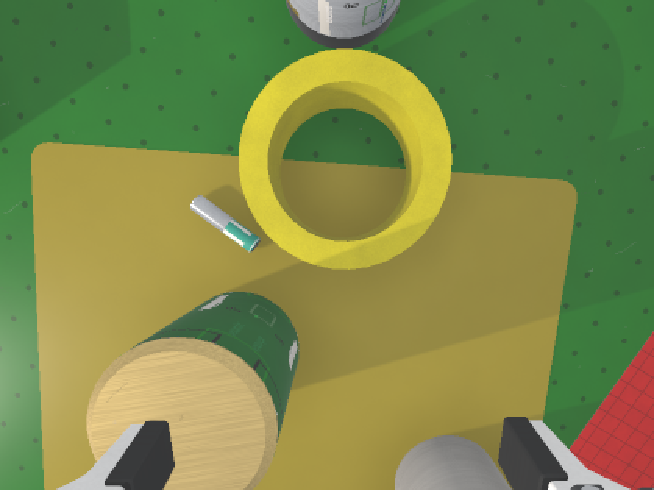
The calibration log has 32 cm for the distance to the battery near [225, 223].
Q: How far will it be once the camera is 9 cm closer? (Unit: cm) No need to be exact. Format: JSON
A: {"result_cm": 23}
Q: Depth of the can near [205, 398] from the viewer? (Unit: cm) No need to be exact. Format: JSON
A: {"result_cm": 20}
